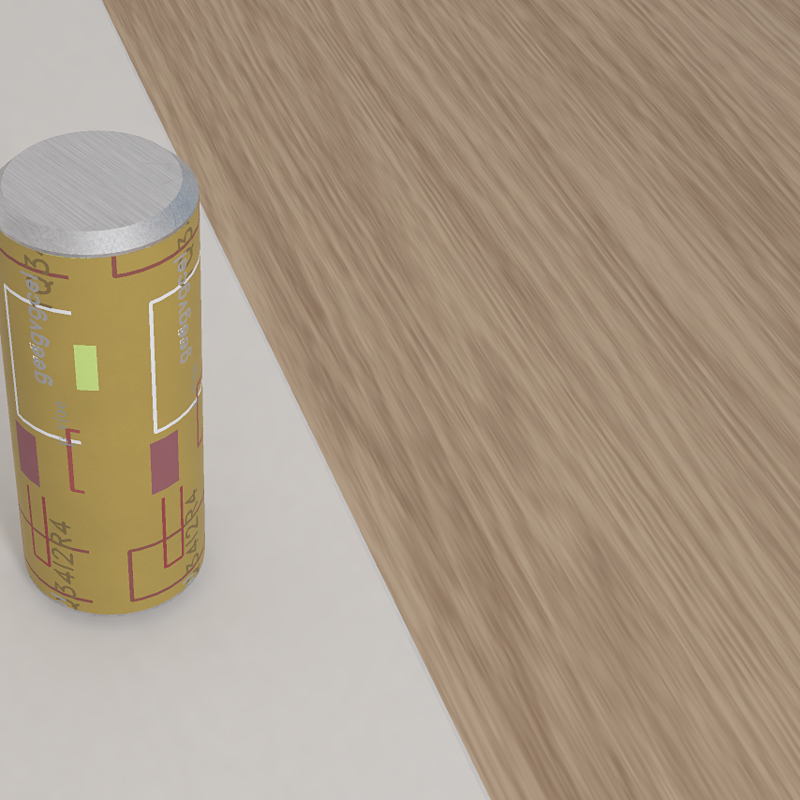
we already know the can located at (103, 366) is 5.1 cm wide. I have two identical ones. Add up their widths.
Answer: 10.2 cm
